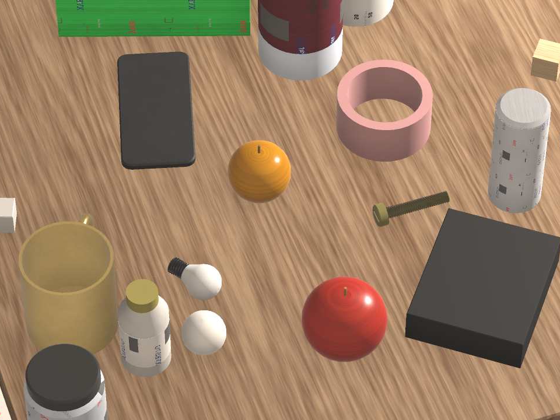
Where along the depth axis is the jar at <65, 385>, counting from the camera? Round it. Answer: 2.3 meters.
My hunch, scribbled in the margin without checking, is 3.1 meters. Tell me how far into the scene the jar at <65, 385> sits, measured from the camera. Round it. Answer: 2.3 meters.
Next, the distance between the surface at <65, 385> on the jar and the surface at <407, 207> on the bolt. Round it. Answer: 0.5 meters.
